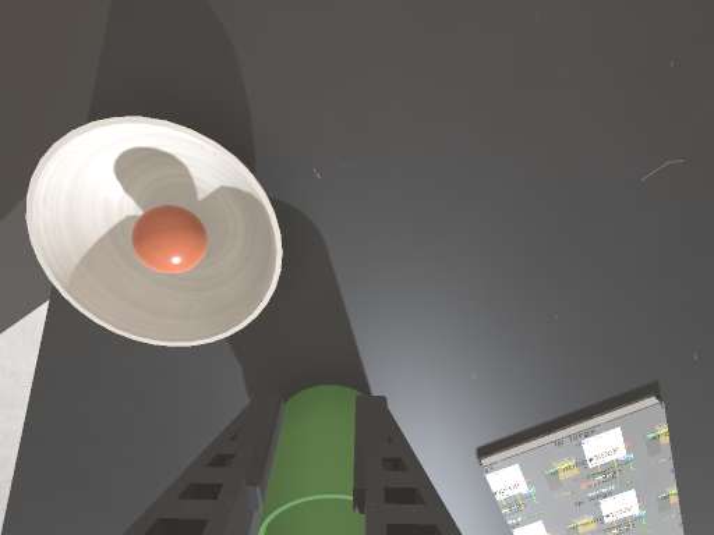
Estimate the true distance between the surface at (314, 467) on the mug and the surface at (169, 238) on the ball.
Straight-line distance, the surface at (314, 467) on the mug to the surface at (169, 238) on the ball: 0.161m.
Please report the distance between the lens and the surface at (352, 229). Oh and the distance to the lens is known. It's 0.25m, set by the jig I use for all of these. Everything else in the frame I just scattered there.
Measured from the camera, the surface at (352, 229) is 0.25m away.
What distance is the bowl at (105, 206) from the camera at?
The depth of the bowl at (105, 206) is 0.222m.
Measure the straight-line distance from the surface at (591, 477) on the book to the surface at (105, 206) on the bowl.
A string stretched from the surface at (591, 477) on the book to the surface at (105, 206) on the bowl would measure 0.461m.
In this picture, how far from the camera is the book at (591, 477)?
The book at (591, 477) is at a depth of 0.355m.
